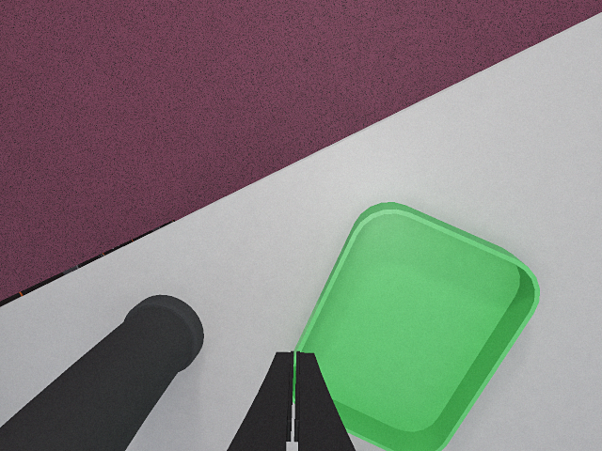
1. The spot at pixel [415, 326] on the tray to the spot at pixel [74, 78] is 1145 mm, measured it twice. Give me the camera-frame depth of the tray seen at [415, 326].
roughly 339 mm
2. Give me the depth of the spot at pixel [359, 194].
roughly 323 mm
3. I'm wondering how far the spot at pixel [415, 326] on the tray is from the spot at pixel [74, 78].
1145 mm
